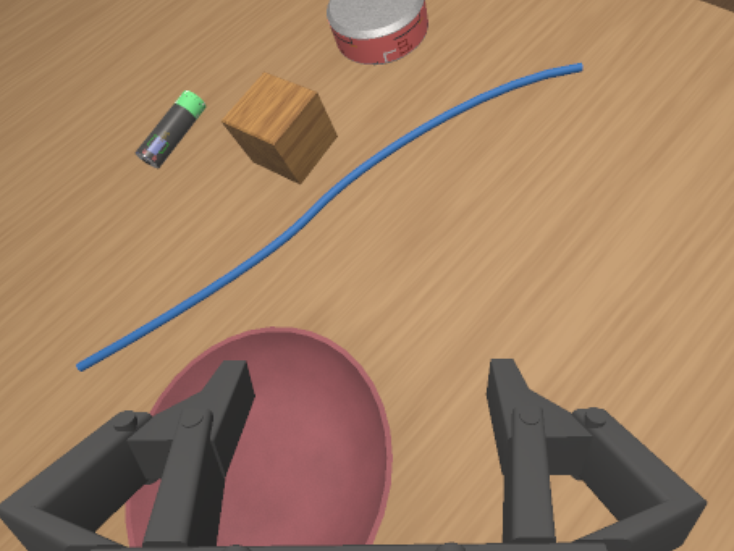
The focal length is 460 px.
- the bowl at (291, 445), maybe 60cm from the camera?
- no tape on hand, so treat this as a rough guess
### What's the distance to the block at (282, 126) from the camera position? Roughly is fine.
32cm

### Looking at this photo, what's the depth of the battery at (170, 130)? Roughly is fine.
39cm

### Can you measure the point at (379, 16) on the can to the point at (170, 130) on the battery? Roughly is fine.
20cm

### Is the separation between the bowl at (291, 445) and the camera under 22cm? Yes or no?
No

